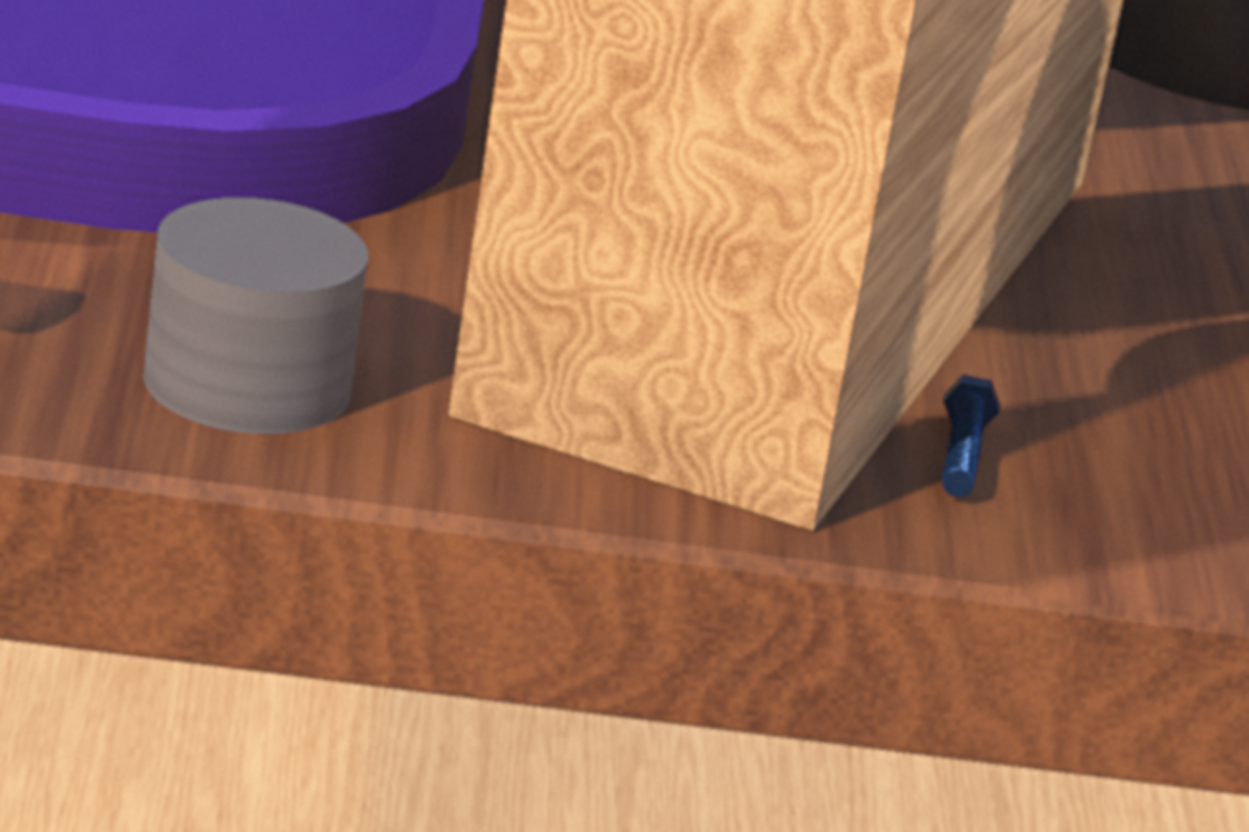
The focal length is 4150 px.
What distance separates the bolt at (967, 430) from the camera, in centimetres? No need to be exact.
62 cm or so.
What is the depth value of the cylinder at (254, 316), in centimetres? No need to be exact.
Close to 59 cm.
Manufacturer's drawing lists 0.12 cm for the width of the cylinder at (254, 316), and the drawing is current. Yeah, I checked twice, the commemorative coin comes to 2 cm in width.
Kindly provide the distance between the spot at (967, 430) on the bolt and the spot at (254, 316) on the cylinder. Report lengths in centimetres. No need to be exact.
My estimate is 11 cm.
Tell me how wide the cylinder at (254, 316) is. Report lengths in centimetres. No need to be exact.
That 0.12 cm doesn't fit this picture. I'd estimate 3 cm.
